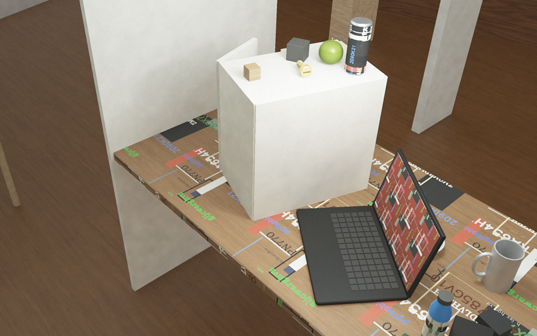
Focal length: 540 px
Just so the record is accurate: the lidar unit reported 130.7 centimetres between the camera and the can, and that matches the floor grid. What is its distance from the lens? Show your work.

Depth ≈ 130.7 cm (as stated)
Answer: 130.7 cm
